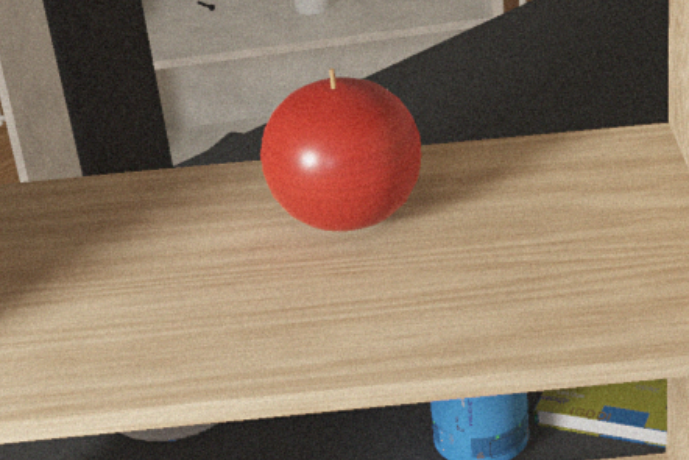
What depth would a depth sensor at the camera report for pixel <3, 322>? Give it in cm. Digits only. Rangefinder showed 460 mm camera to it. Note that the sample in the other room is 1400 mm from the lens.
46
